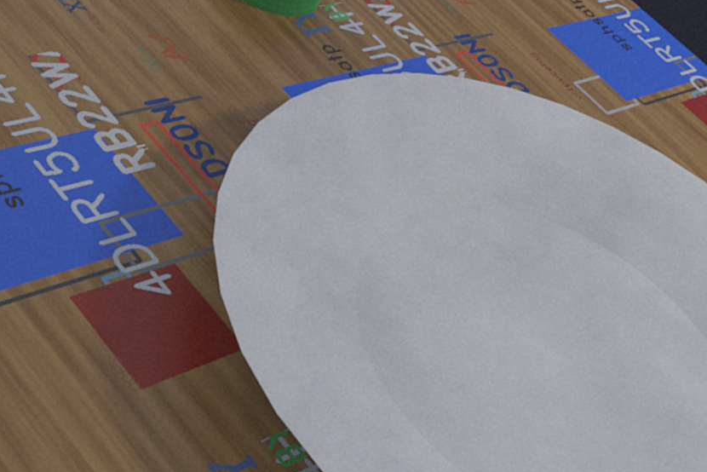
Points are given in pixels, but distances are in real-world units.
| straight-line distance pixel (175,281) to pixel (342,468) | 88 mm |
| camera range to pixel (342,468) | 352 mm |
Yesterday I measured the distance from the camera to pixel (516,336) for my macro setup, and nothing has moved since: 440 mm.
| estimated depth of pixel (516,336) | 440 mm |
